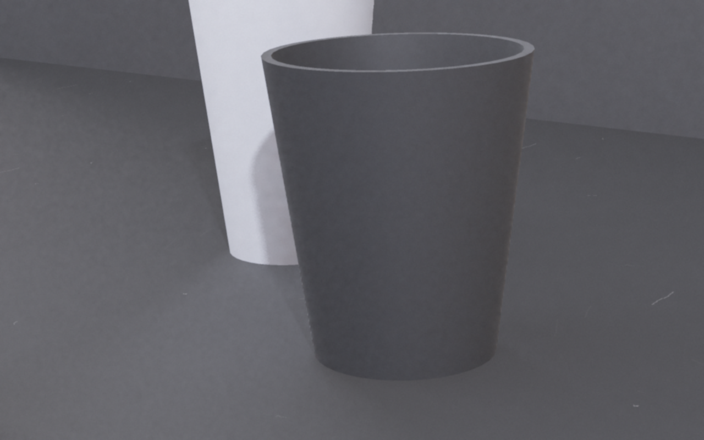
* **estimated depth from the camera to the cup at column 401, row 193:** 0.43 m.
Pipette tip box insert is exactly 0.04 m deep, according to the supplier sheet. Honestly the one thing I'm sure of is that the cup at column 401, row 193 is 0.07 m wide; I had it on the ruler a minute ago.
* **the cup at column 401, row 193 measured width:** 0.07 m.
